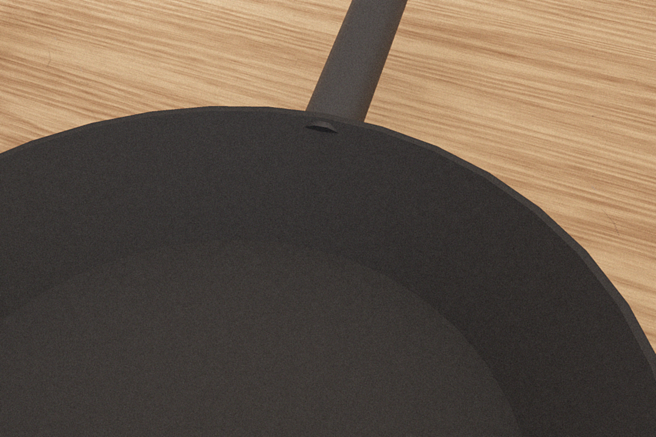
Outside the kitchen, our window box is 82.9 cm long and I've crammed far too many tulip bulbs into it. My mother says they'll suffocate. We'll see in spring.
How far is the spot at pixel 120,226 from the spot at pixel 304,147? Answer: 7.2 cm
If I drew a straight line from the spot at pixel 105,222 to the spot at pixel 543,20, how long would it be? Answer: 25.5 cm
